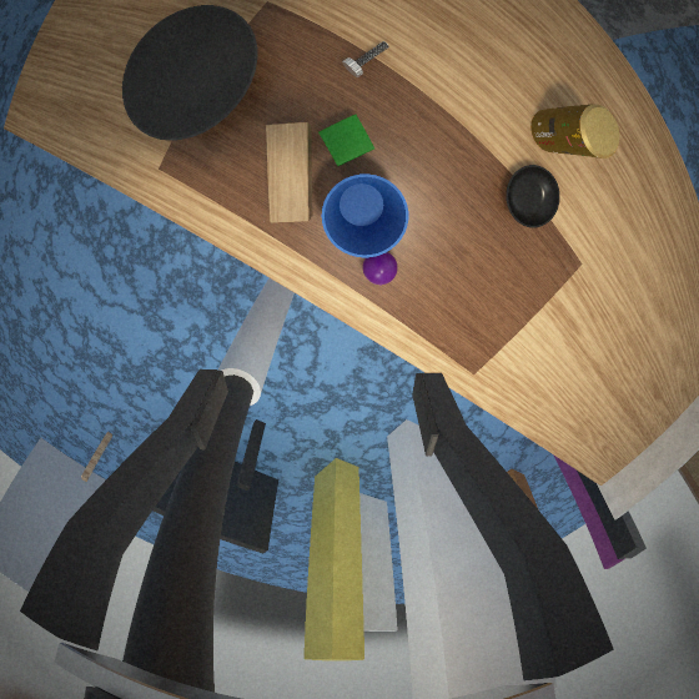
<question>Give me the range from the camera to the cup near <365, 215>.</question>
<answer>Roughly 40 centimeters from the viewpoint.</answer>
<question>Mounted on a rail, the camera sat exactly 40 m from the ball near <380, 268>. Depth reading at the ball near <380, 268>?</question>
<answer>About 40 centimeters, going by the photo. Is 40 m a typo?</answer>
